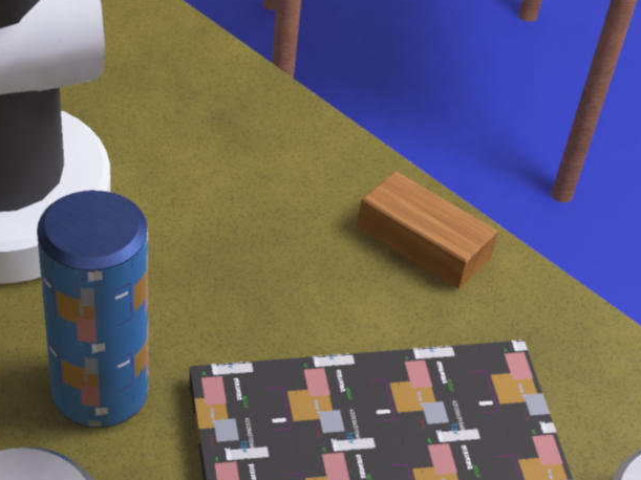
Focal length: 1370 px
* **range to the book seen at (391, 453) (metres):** 0.72
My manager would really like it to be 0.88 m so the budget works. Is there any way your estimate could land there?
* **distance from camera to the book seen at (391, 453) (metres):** 0.72
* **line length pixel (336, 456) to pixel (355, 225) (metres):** 0.185
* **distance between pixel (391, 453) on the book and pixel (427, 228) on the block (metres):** 0.157
